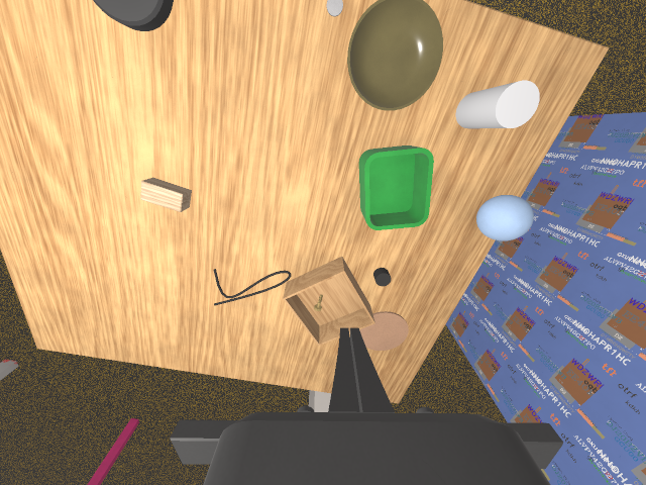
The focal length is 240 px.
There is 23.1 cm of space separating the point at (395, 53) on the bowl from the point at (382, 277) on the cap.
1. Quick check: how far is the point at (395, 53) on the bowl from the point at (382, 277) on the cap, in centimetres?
23.1 cm.
